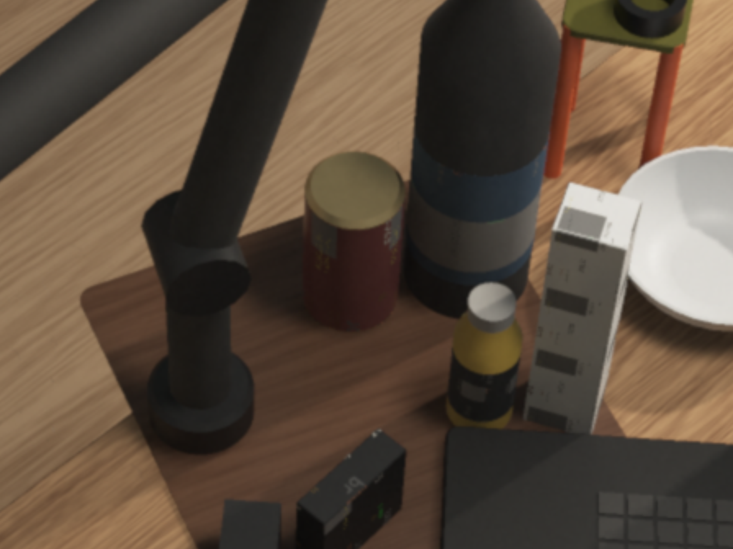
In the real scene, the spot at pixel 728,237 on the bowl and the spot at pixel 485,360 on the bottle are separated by 26 centimeters, point to point.
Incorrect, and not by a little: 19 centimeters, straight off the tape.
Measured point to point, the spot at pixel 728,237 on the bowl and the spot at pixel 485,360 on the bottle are 19 centimeters apart.
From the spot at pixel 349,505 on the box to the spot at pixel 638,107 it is 33 centimeters.
